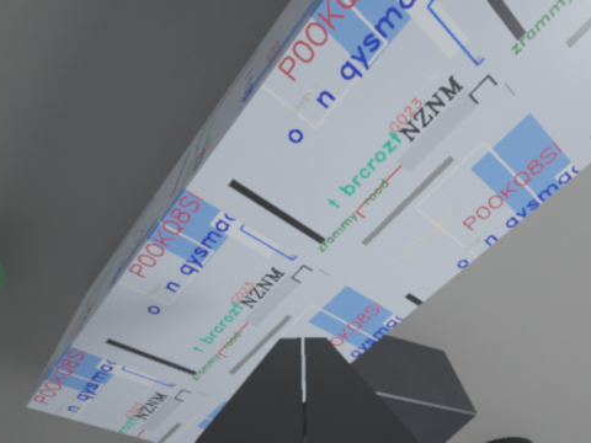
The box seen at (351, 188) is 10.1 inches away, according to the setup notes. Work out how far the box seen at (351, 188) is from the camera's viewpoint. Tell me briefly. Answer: That's 10.1 inches.
